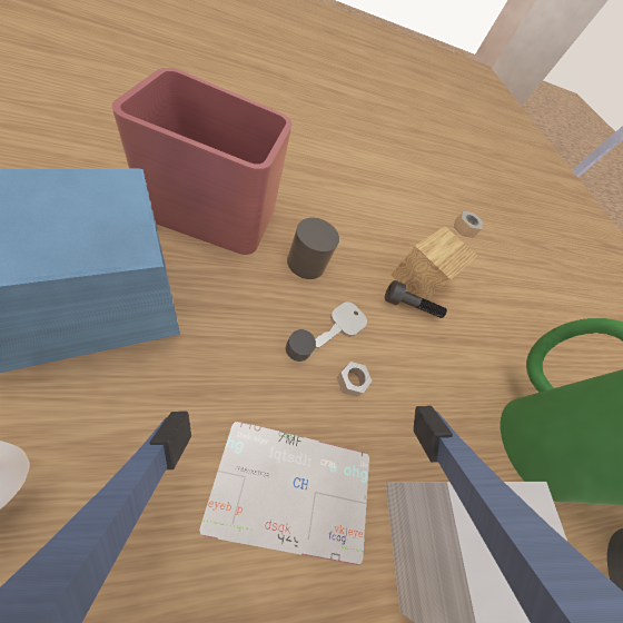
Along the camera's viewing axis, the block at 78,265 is 11 cm out.
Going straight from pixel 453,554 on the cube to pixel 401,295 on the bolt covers 16 cm.
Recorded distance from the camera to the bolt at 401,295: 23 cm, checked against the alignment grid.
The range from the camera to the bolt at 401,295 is 23 cm.
